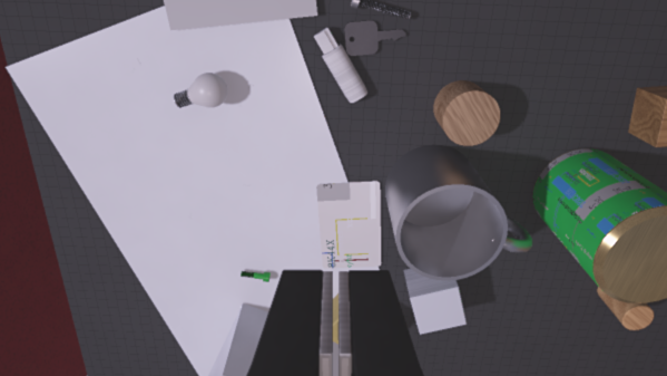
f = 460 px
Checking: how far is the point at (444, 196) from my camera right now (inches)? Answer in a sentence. In camera coordinates, the point at (444, 196) has a depth of 15.4 inches.
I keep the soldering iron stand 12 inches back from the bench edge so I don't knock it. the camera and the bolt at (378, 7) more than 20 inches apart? nope
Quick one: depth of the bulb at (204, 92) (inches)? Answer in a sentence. The z-distance from the camera to the bulb at (204, 92) is 13 inches.
